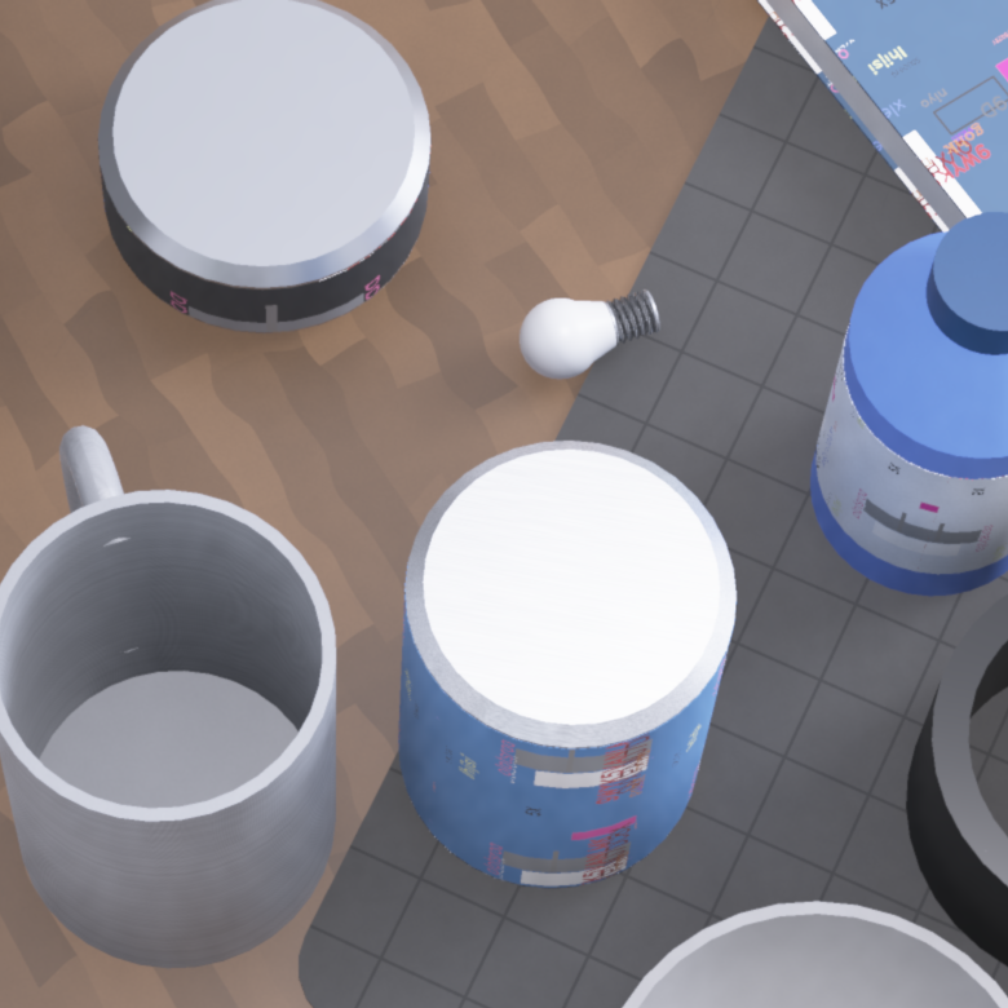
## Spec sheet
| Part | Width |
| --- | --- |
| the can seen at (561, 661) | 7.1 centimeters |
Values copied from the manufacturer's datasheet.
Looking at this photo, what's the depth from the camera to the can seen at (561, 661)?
91.8 centimeters
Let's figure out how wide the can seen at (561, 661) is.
7.1 centimeters
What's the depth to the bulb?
105 centimeters
